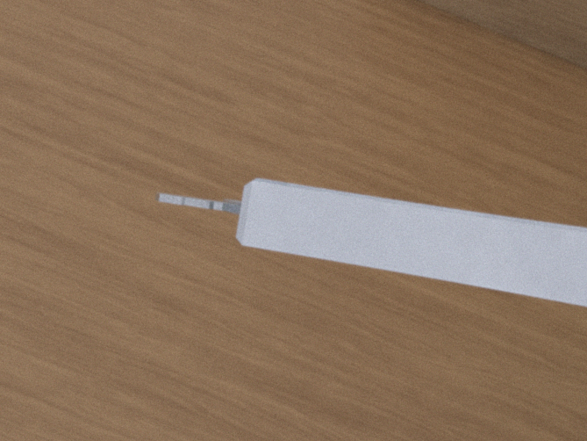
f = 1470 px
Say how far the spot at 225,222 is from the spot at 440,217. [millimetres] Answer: 1583 millimeters
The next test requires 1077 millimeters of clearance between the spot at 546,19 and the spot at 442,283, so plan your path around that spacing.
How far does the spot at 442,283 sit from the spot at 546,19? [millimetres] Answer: 589 millimeters
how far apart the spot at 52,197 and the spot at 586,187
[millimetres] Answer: 807 millimeters
